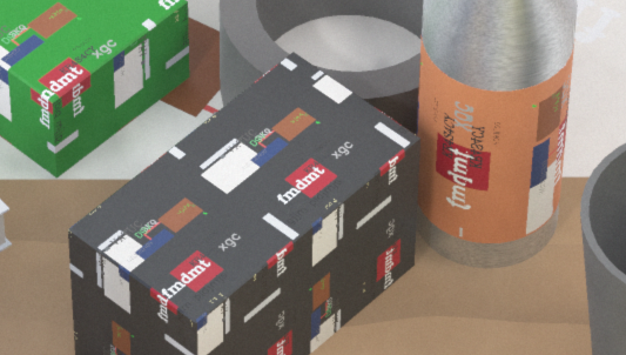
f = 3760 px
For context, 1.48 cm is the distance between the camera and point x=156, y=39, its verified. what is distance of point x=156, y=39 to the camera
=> I think there's been a mix-up: it looks like 1.48 m, not 1.48 cm.
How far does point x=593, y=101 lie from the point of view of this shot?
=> ~1.51 m
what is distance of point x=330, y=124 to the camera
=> ~1.4 m
